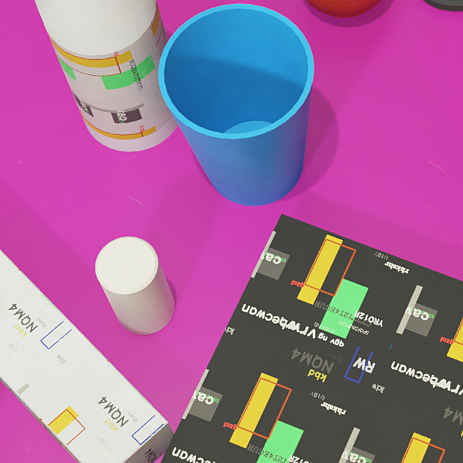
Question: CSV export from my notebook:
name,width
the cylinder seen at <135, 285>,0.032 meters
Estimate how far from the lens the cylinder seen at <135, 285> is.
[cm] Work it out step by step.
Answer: True span = 3.2 cm (your figure)
Edges: (107, 298), (163, 272)
Span in pixels = sqrt((163 - 107)^2 + (298 - 272)^2) = 62 px
Focal length: about 1490 px
Depth = focal length * true span / span in pixels = 1490 * 3.2 / 62 = 76.9 cm
